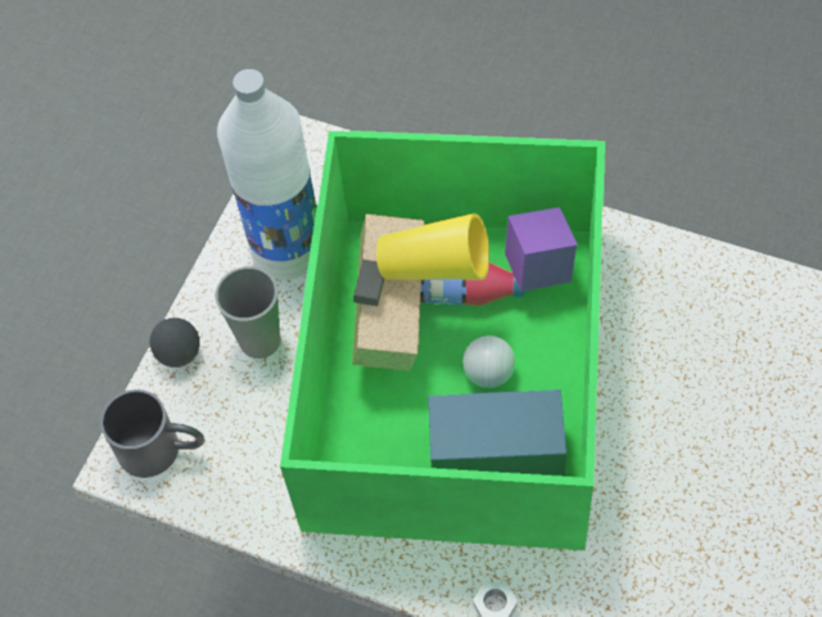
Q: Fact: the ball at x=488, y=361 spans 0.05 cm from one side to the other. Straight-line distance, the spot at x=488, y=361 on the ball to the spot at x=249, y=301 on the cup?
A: Roughly 0.28 meters in a straight line.
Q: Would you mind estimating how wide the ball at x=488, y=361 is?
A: It looks closer to 0.05 meters, so I'd double-check that 0.05 cm.
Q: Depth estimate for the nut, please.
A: About 1.53 meters from the camera.
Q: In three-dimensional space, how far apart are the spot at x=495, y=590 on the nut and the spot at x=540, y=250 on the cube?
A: Approximately 0.37 meters.
